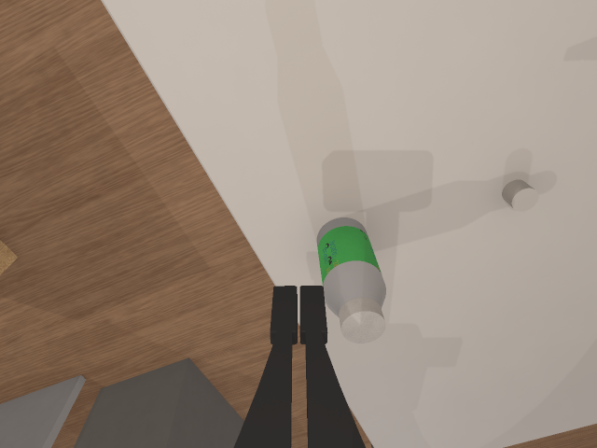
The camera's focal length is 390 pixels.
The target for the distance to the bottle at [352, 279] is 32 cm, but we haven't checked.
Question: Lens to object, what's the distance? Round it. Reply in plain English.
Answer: 27 cm, roughly.

